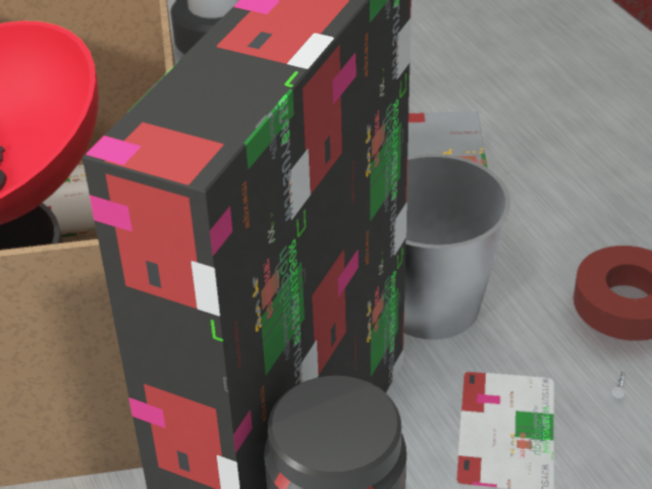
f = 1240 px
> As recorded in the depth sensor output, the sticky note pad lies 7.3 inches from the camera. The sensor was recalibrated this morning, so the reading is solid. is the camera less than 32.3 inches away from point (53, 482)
yes
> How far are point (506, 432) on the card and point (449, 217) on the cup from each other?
5.9 inches
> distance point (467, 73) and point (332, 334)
17.2 inches
